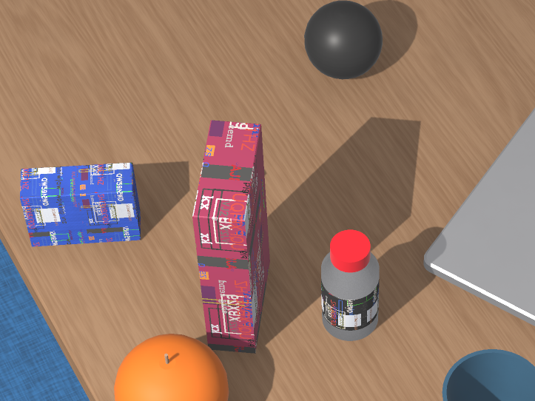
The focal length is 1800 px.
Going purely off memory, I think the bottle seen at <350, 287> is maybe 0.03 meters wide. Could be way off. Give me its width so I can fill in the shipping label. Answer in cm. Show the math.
Distance from the camera ≈ 135.2 cm
Endpoints: (321, 285), (378, 285)
Apparent span = 378 - 321 = 57 px
Physical span = distance from the camera · apparent span / focal length = 135.2 · 57 / 1800 = 4.3 cm
